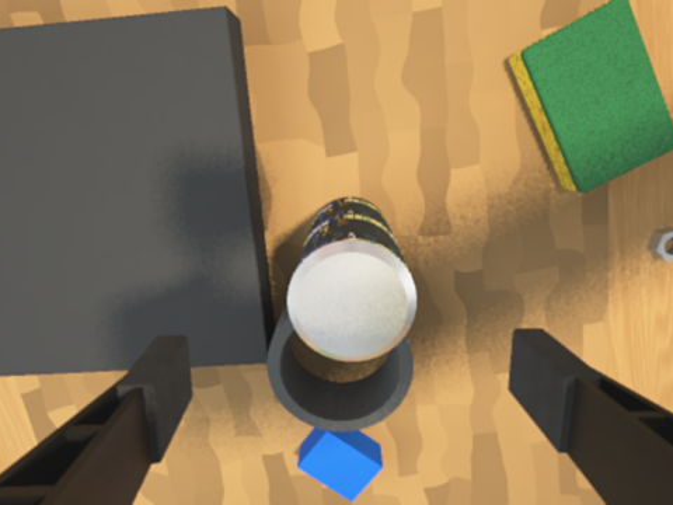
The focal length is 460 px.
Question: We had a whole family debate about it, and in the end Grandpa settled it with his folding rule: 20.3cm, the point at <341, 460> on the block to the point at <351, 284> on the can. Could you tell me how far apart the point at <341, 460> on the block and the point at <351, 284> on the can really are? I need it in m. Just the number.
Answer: 0.203

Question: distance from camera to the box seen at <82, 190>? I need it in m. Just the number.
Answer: 0.275

